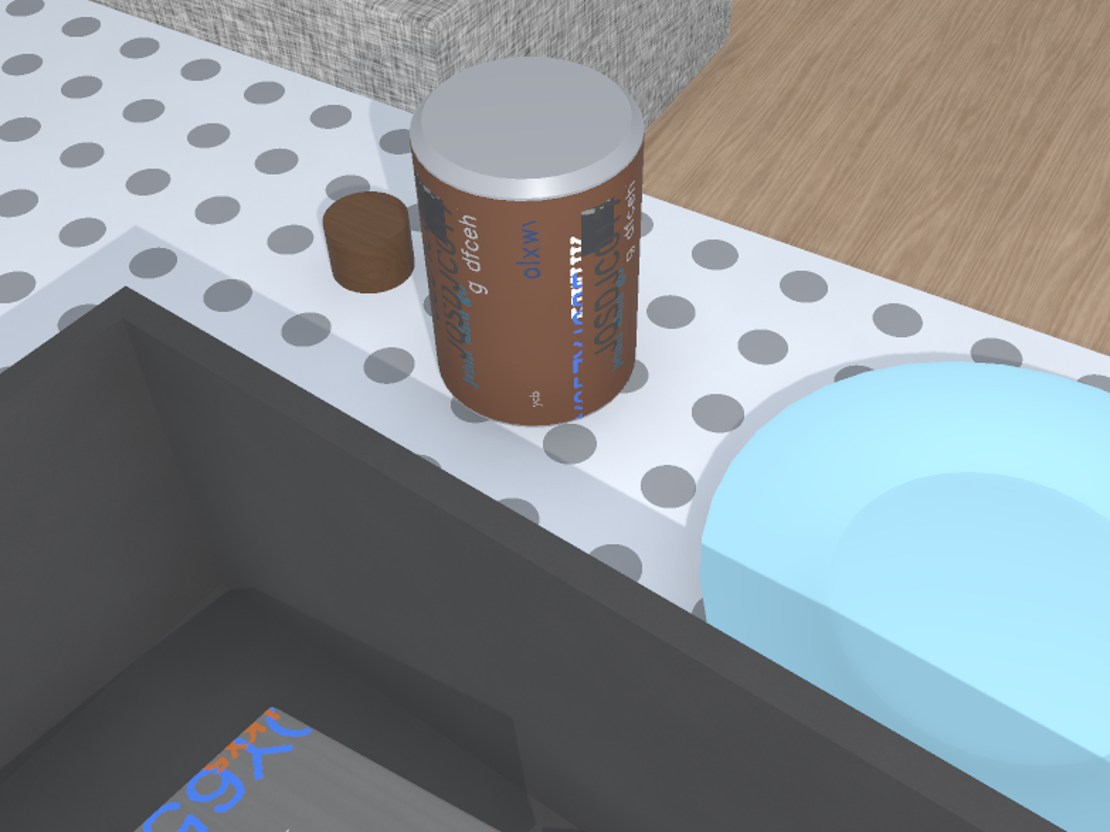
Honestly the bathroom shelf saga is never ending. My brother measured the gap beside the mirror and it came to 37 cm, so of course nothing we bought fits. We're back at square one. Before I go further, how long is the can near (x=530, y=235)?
around 12.5 cm

